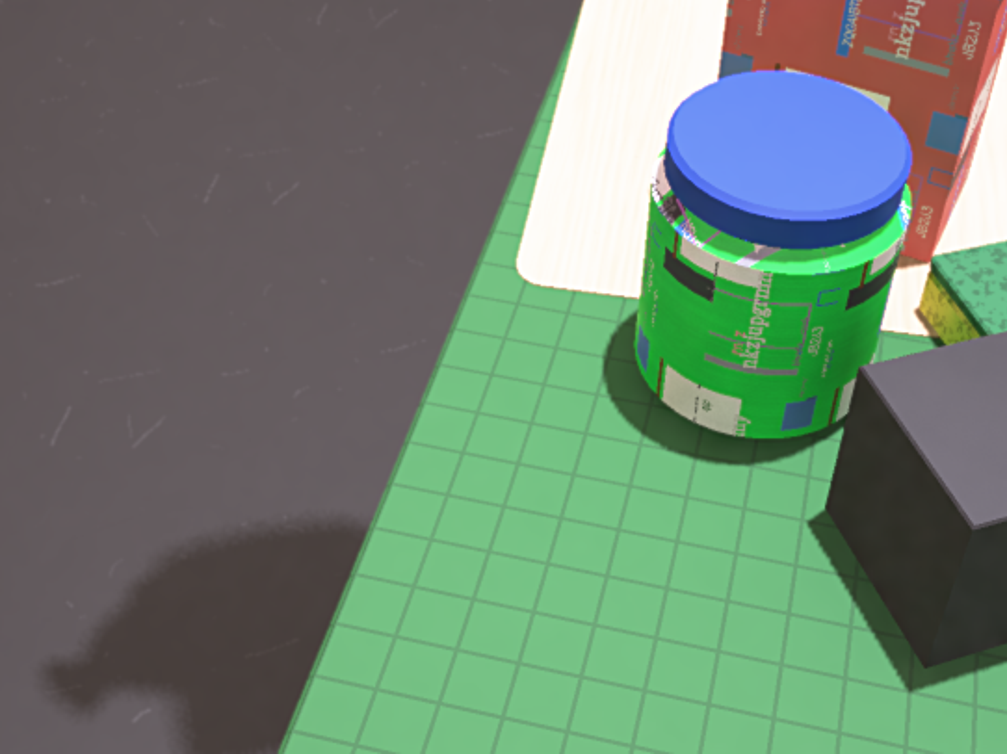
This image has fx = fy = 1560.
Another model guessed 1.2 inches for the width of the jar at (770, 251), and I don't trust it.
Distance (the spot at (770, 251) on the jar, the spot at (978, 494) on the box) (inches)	3.7
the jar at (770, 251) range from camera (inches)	18.4
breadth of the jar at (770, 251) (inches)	3.1
